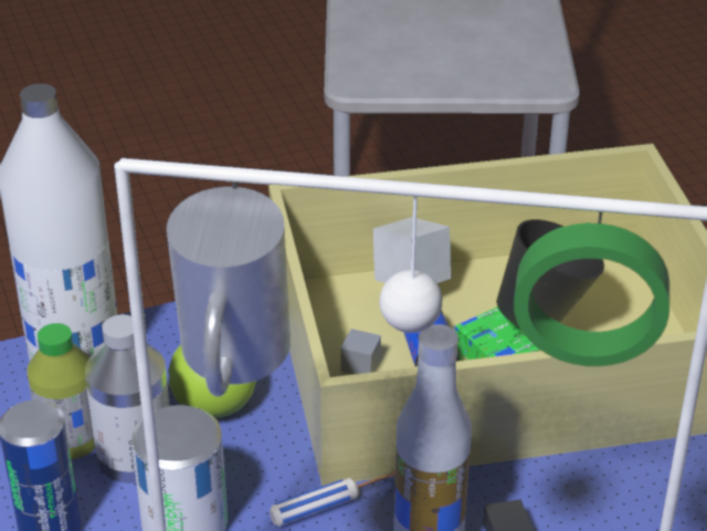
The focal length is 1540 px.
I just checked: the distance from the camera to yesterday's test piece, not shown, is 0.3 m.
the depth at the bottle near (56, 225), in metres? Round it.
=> Along the camera's viewing axis, the bottle near (56, 225) is 1.3 m out.
